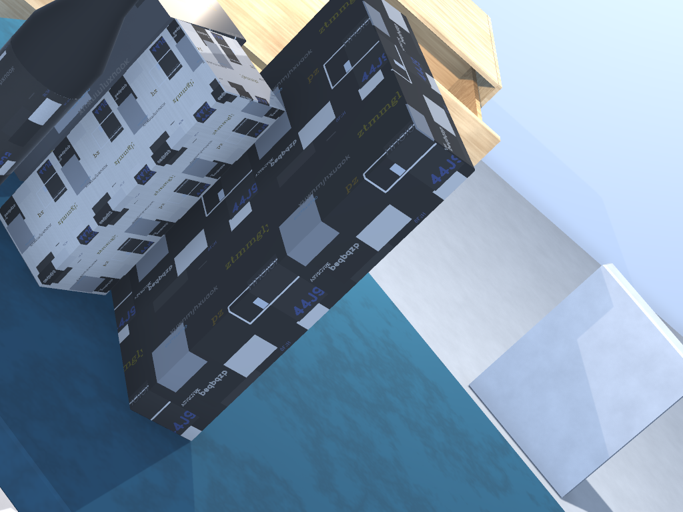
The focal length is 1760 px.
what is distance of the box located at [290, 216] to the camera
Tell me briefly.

Roughly 1140 mm.

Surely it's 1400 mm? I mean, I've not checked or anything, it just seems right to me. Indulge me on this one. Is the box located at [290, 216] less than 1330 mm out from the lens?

yes

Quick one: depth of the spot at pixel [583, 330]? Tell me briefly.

About 3316 mm.

